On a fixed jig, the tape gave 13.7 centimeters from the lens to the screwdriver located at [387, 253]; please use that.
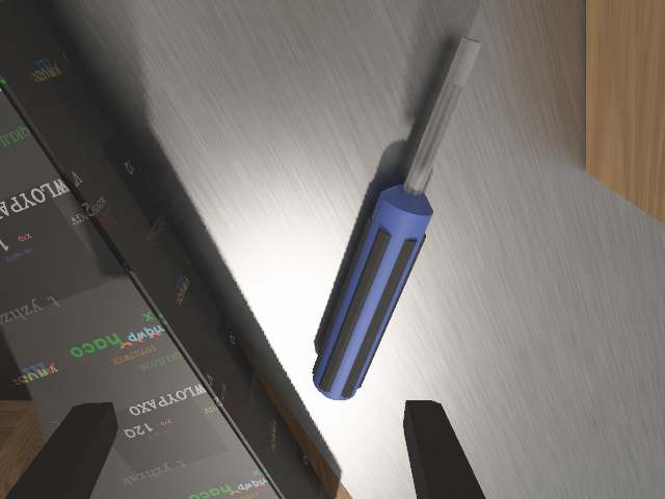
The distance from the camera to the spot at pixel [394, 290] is 14.2 centimeters.
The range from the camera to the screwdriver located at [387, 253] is 13.7 centimeters.
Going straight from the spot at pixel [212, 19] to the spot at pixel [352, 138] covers 4.6 centimeters.
